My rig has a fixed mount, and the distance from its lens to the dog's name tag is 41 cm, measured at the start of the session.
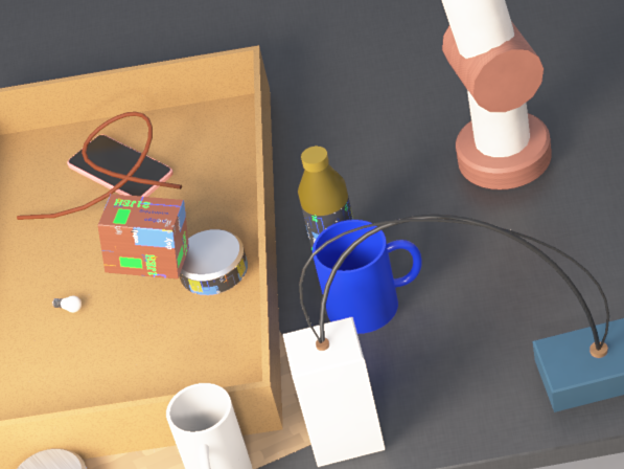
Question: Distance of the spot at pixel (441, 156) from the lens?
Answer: It's about 212 cm away.

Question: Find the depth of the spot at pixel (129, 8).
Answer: Roughly 247 cm.

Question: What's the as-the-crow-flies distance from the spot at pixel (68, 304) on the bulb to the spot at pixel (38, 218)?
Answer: Around 18 cm.

